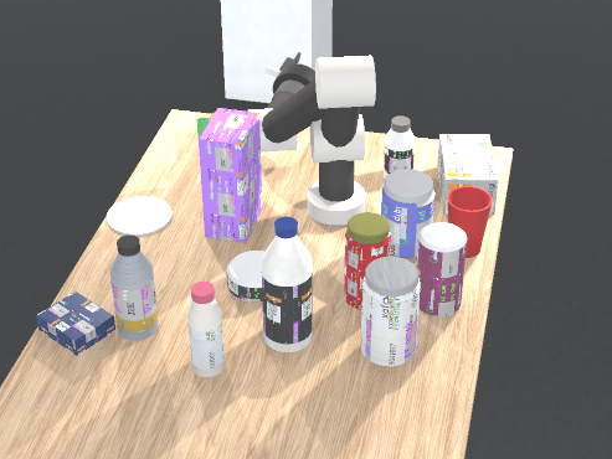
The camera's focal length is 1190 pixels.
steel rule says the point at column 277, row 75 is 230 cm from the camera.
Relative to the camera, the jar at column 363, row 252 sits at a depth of 181 cm.
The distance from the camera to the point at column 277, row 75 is 230 cm.
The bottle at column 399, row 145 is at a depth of 212 cm.
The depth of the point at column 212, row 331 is 171 cm.
